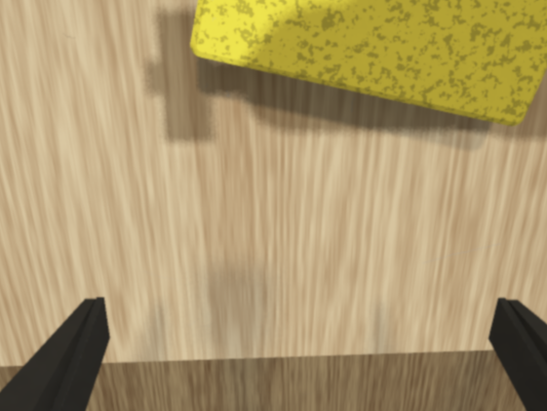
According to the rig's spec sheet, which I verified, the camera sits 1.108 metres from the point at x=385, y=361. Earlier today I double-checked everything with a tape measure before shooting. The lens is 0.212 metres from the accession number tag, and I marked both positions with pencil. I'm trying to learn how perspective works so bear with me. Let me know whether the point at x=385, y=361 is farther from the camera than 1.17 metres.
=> nope
